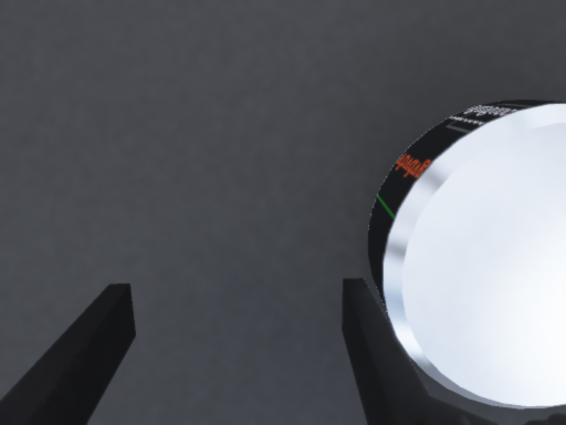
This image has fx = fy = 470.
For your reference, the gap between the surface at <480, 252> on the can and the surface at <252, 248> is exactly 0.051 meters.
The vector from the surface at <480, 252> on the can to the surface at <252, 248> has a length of 0.051 meters.
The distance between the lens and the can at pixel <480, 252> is 0.084 meters.
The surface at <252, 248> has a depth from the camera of 0.112 meters.
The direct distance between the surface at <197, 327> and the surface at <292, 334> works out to 0.024 meters.
